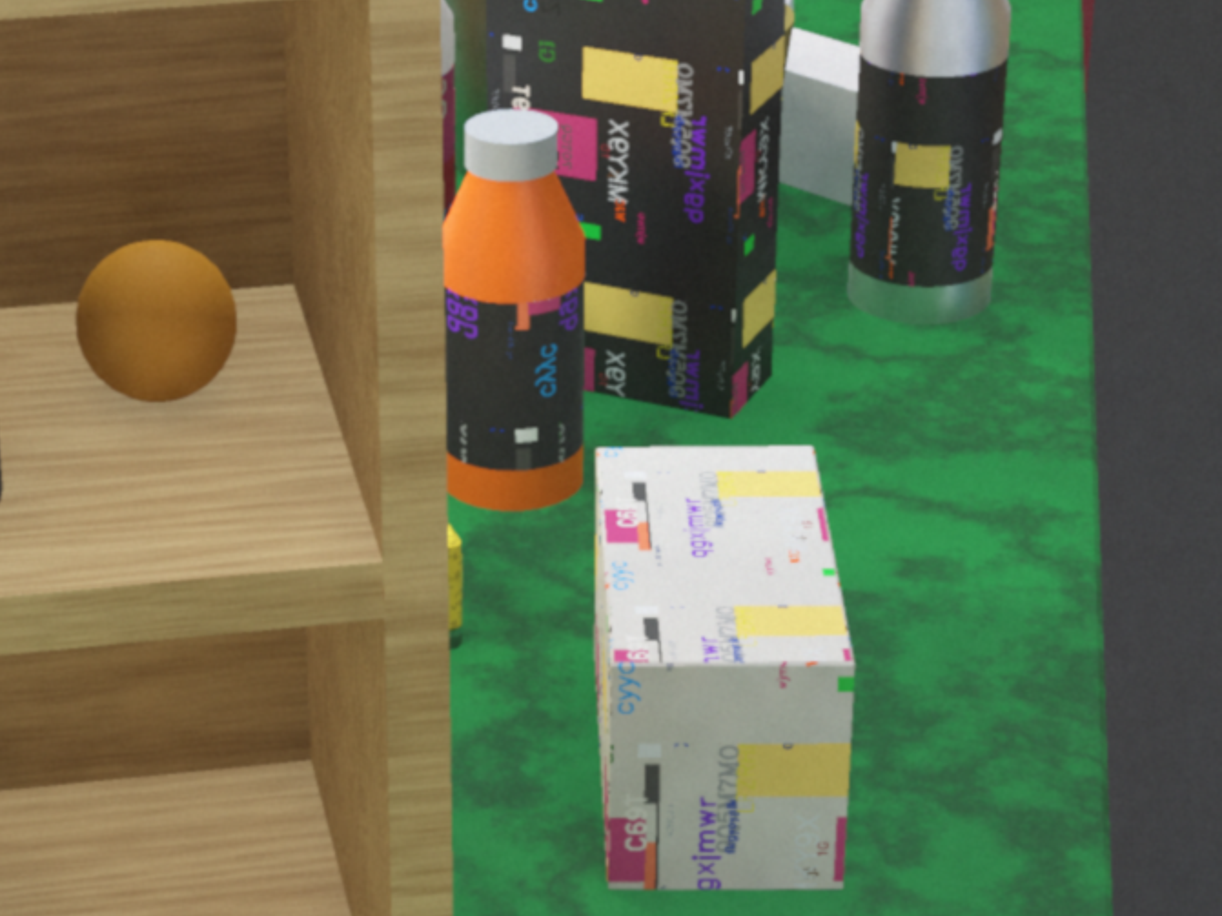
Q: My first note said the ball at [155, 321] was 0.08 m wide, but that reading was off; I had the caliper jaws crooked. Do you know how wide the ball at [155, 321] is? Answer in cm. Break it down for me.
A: Depth ≈ 82.8 cm
Endpoints: (77, 321), (235, 321)
Apparent size = 235 - 77 = 158 px
Focal length ≈ 3400 px
Real size = depth · apparent size / focal length = 82.8 · 158 / 3400 = 3.8 cm
